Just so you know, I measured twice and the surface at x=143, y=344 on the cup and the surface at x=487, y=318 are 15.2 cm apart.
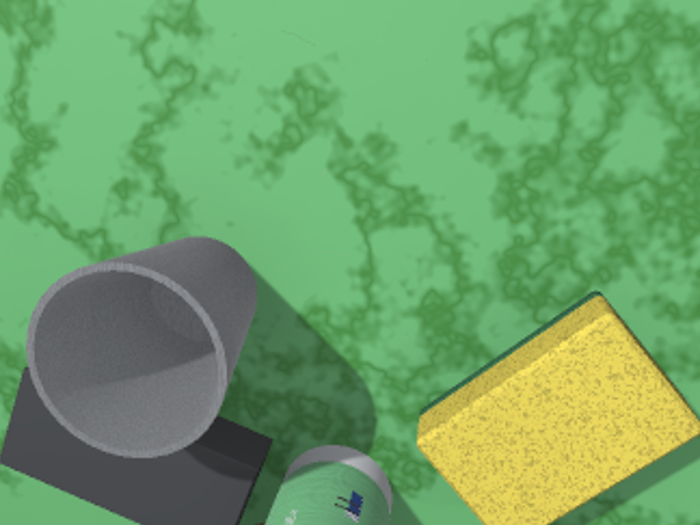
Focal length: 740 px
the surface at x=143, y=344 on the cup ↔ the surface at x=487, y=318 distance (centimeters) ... 15.2
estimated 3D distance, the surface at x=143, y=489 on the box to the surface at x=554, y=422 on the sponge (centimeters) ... 18.7
